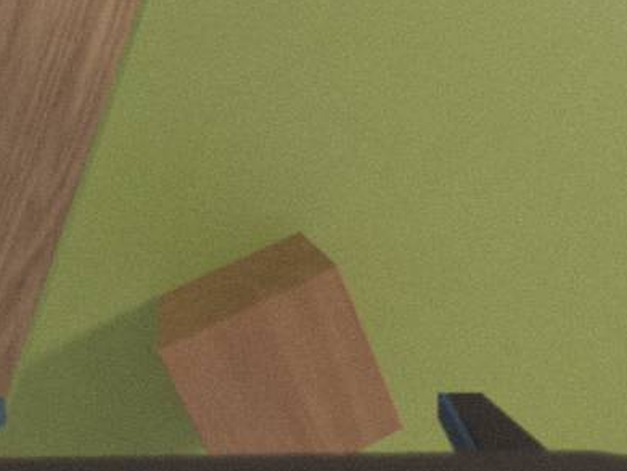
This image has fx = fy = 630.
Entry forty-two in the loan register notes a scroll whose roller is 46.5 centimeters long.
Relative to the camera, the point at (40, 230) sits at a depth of 107.9 centimeters.
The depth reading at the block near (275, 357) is 15.2 centimeters.
